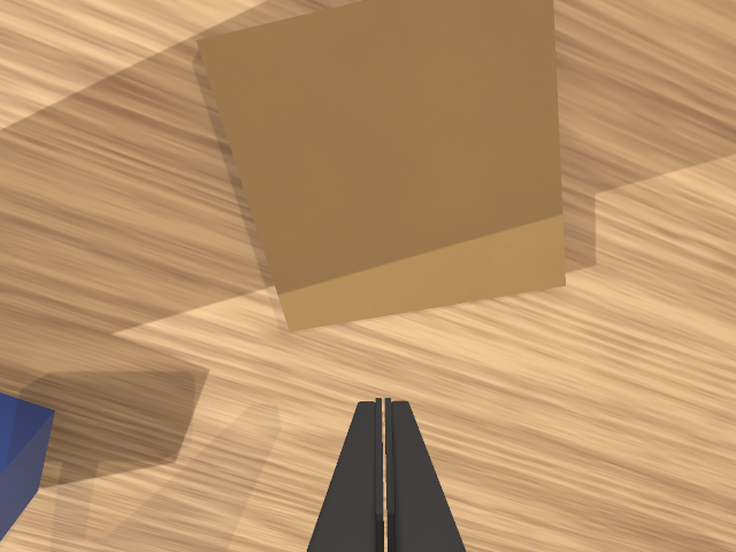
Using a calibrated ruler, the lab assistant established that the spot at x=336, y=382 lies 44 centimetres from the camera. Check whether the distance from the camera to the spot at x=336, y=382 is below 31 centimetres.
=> No.
